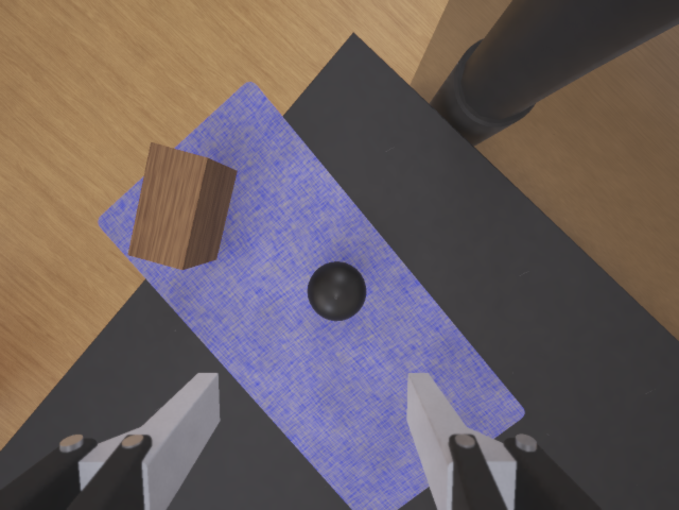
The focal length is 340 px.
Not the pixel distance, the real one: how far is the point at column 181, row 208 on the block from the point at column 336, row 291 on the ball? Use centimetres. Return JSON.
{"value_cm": 16}
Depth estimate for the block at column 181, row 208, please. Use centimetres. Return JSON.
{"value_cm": 30.2}
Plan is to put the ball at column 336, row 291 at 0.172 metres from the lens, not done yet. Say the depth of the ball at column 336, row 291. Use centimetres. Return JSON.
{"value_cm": 32.6}
